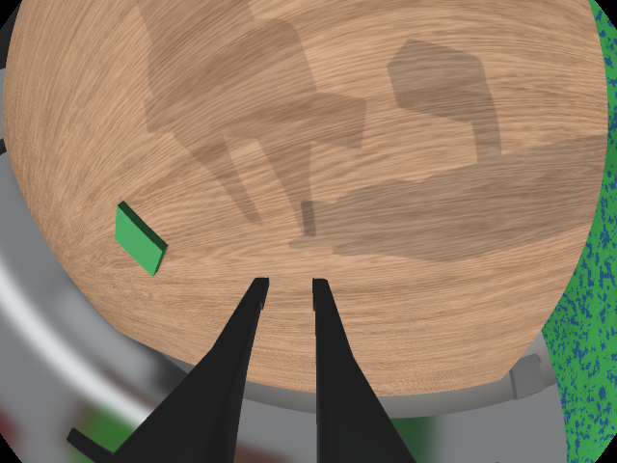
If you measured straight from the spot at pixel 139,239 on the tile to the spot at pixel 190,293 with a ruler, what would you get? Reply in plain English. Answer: It comes to 8.1 centimetres.
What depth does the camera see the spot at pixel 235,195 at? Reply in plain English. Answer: 13.2 centimetres or so.
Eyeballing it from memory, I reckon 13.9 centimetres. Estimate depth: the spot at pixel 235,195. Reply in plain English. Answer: 13.2 centimetres or so.
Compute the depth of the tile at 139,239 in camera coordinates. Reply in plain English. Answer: About 17.5 centimetres.
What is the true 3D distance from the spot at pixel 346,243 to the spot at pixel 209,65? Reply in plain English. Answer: Straight line: 12.7 centimetres.
